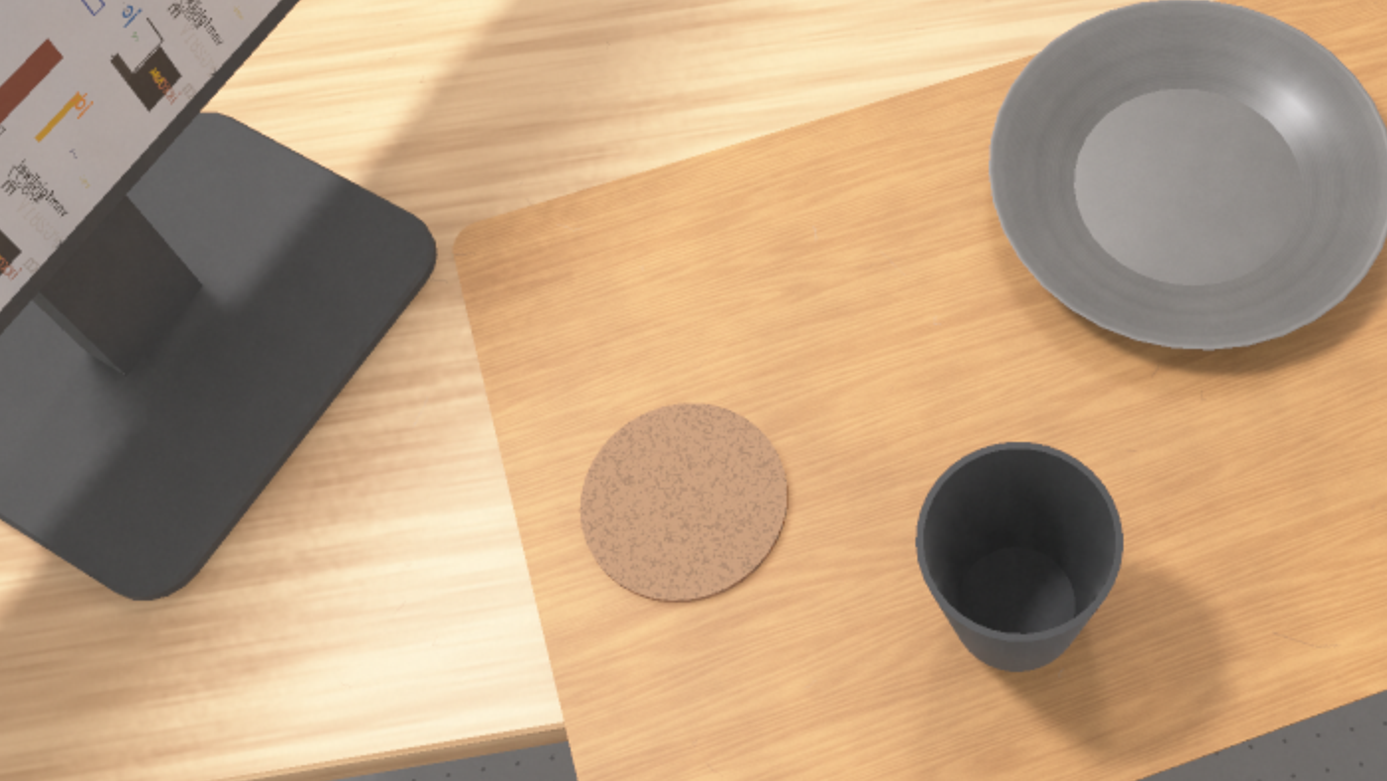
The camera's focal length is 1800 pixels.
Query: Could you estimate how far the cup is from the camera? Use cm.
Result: 80.7cm
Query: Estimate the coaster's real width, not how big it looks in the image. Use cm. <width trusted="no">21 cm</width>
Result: 9.5cm
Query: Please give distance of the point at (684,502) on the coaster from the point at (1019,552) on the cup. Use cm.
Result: 15.5cm
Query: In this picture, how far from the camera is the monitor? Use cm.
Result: 68.5cm
